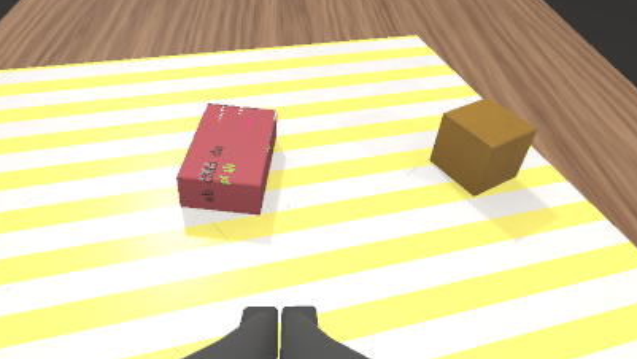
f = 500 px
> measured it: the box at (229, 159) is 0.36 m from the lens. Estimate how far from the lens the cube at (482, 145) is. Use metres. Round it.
Depth: 0.37 m.
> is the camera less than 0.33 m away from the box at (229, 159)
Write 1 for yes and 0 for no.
0
